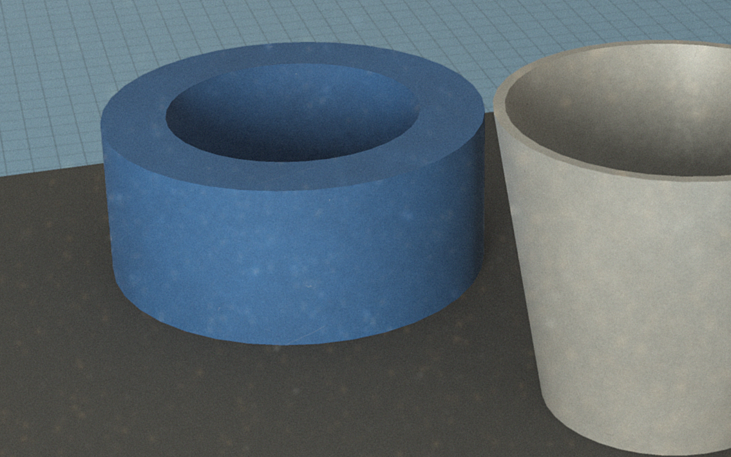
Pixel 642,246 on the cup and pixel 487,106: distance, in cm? 193.7 cm.
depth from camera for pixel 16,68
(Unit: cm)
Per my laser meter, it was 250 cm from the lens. 250 cm.
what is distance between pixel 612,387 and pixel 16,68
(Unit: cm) 210.9 cm.
